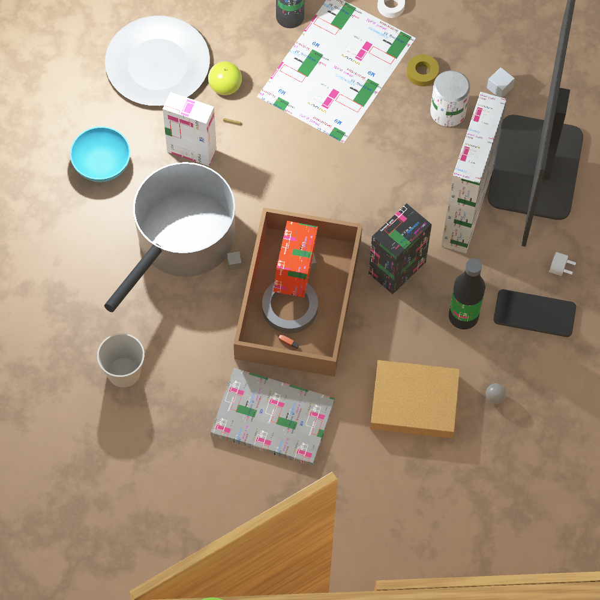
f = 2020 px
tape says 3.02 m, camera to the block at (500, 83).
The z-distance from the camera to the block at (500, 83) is 3.02 m.
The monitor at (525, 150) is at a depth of 3 m.
